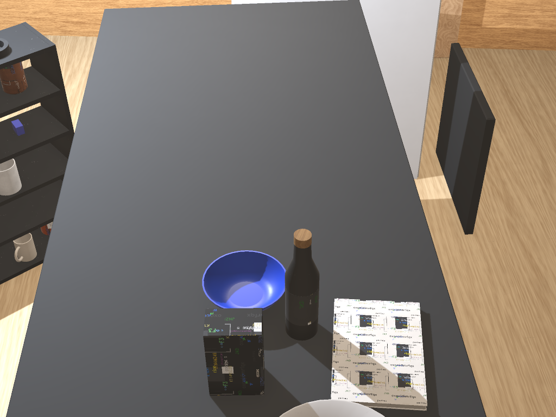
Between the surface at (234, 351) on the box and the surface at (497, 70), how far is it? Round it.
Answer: That's roughly 299 centimeters.
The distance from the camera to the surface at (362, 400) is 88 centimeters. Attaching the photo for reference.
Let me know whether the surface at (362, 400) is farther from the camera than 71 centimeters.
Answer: Yep.
